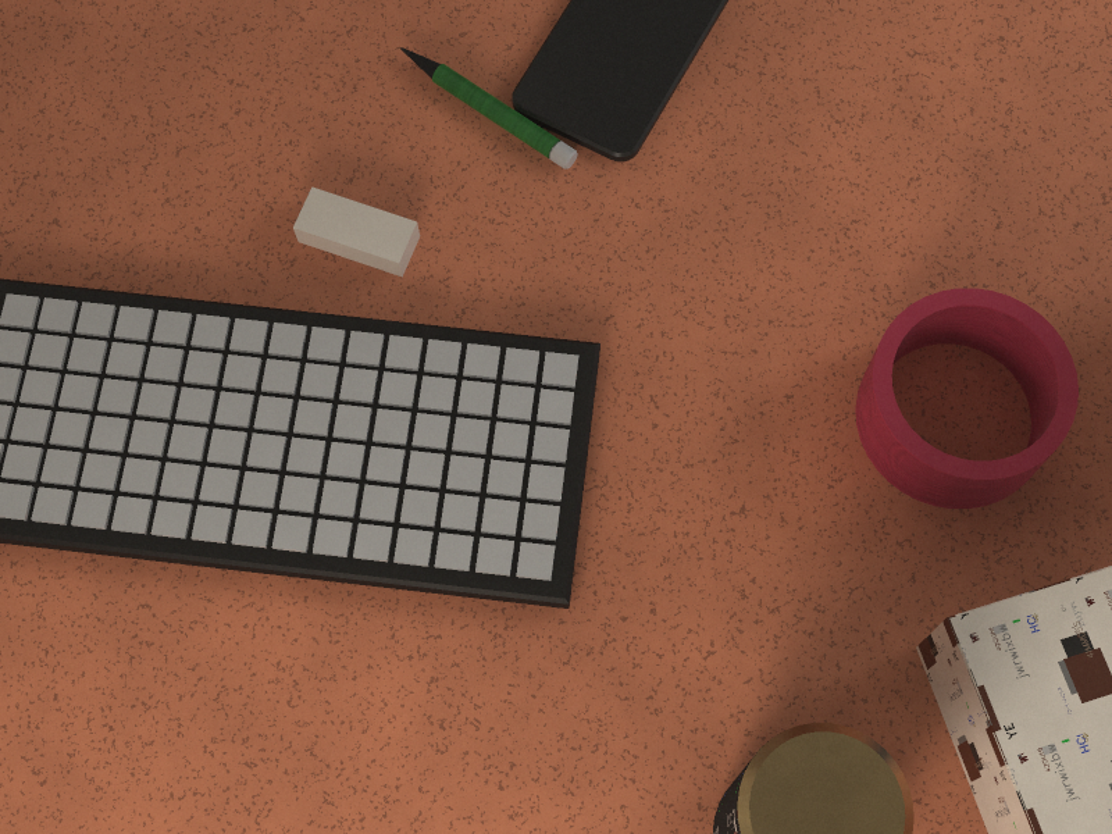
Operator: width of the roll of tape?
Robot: 91 mm
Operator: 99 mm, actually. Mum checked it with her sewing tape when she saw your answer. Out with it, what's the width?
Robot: 99 mm
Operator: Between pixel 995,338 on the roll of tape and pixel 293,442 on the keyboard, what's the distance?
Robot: 367 mm
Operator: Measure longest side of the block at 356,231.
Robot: 65 mm
